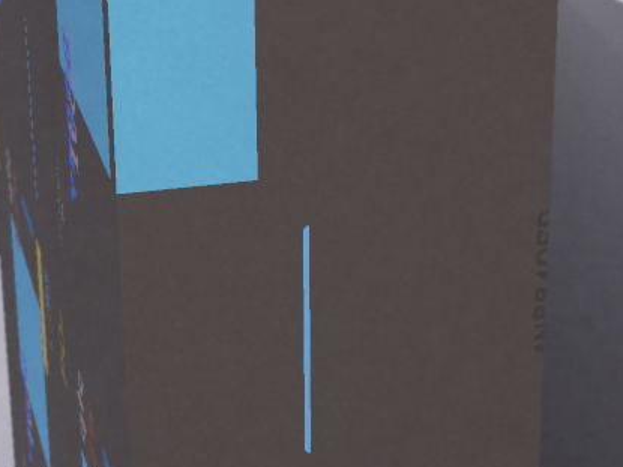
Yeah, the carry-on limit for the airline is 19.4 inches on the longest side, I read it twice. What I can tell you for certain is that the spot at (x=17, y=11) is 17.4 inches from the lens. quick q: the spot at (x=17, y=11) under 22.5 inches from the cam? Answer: yep
